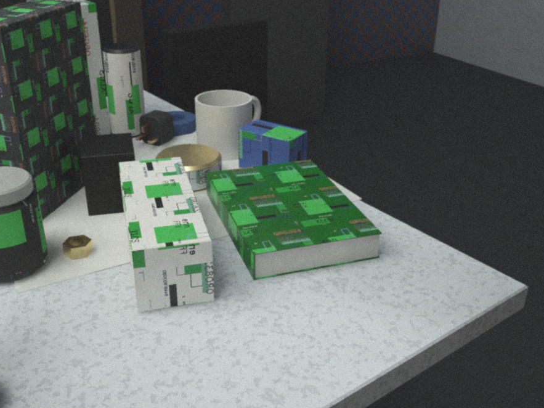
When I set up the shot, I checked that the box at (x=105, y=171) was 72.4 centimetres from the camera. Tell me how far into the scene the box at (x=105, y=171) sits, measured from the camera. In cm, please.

72.4 centimetres.

